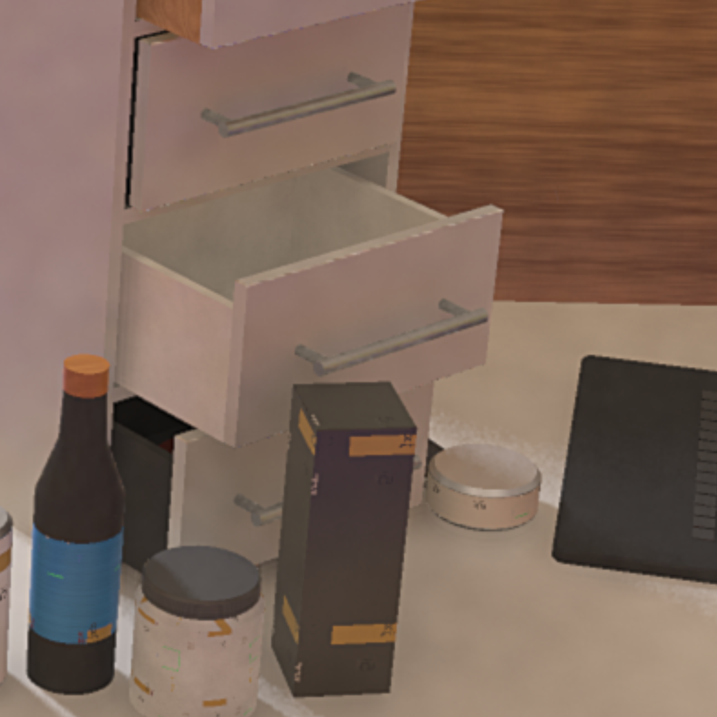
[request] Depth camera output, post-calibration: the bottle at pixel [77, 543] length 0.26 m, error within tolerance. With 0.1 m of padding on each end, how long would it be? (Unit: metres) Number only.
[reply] 0.46
